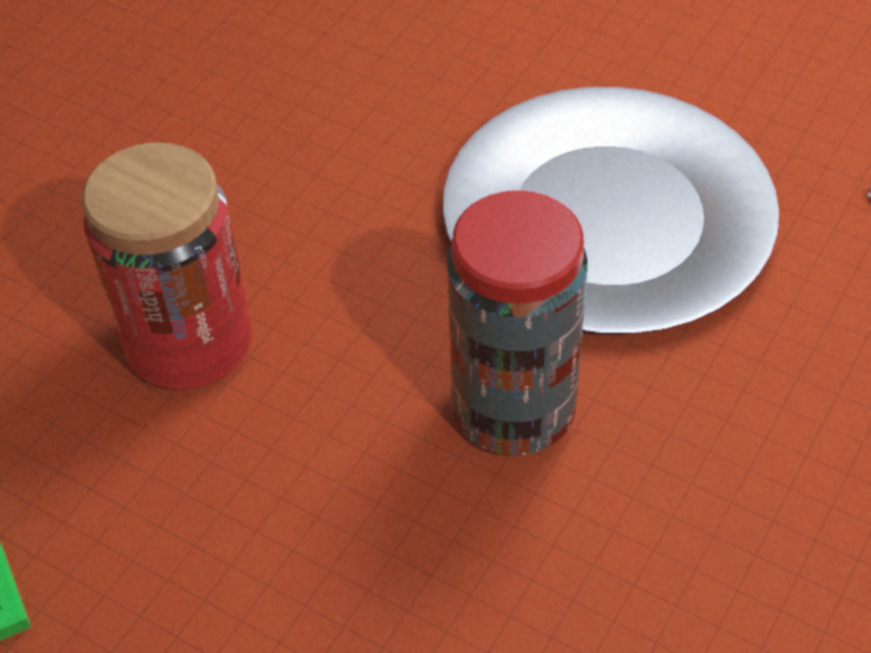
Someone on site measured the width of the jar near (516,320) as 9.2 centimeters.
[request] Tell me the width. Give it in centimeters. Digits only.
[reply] 9.2
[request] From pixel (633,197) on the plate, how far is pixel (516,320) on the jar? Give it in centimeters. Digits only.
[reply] 33.1
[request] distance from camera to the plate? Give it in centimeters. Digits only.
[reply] 124.6
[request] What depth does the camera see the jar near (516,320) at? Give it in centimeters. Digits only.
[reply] 95.6
